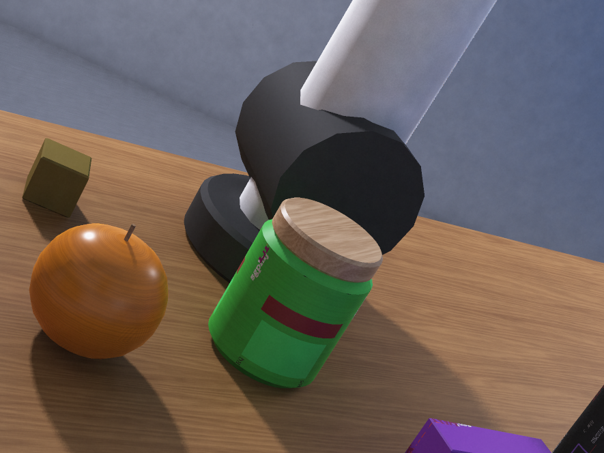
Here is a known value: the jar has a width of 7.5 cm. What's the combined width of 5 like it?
37.5 cm
